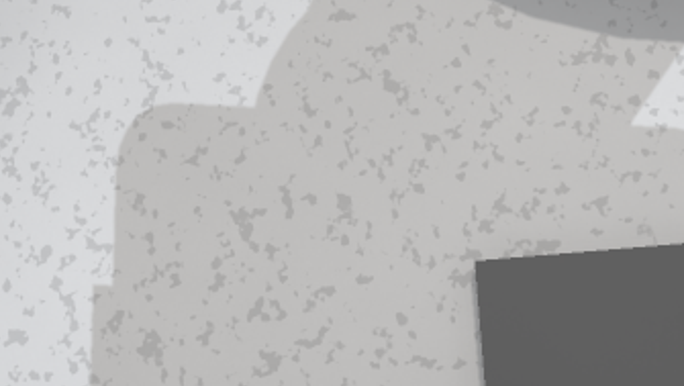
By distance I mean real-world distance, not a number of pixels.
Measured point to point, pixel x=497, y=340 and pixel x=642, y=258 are 3 centimeters apart.
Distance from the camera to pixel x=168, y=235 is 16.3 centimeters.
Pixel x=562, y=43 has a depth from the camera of 15.6 centimeters.
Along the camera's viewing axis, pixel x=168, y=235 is 16.3 centimeters out.
